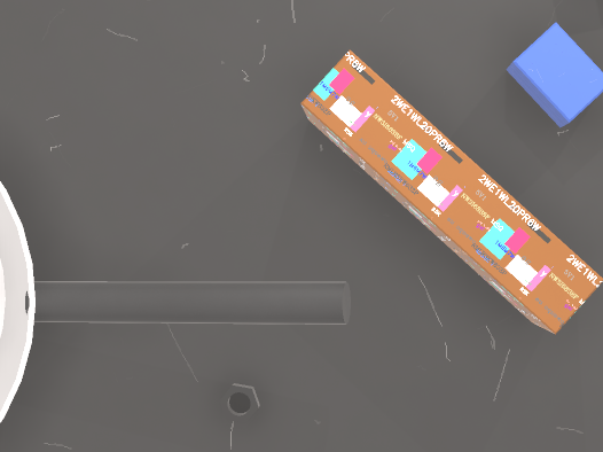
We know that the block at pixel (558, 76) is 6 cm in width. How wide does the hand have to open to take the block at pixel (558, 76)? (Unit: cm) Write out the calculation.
Actual size ≈ 6.0 cm (from the question)
There's nothing to calculate: the width is 6.0 cm.
